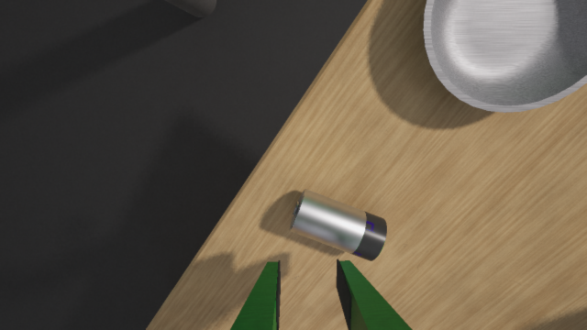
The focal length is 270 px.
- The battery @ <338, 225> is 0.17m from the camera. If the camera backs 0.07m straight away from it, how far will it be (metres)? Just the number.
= 0.24
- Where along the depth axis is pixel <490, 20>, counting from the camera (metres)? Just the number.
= 0.15
